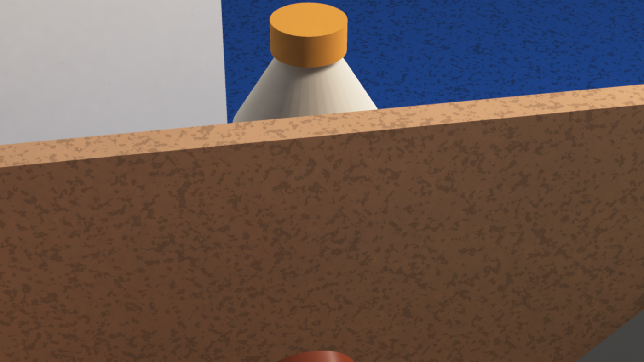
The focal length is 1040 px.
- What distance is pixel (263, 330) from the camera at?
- 34 cm.
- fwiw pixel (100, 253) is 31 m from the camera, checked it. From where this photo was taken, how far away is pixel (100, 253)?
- Roughly 31 cm. The 31 m figure must have the wrong number or unit.
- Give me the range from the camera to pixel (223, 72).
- 71 cm.
